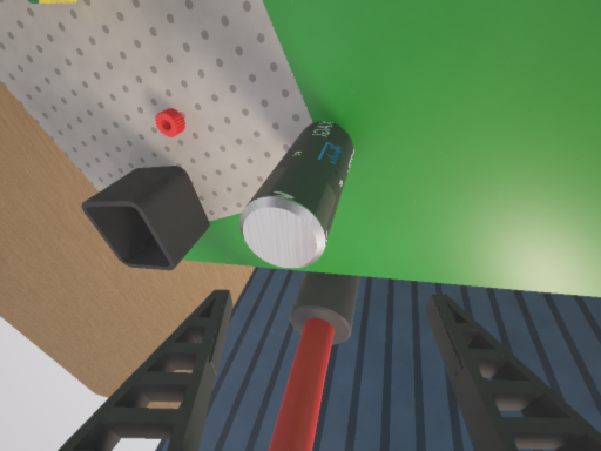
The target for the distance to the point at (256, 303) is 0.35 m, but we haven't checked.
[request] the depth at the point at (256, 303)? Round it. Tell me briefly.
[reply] Roughly 0.75 m from the viewpoint.
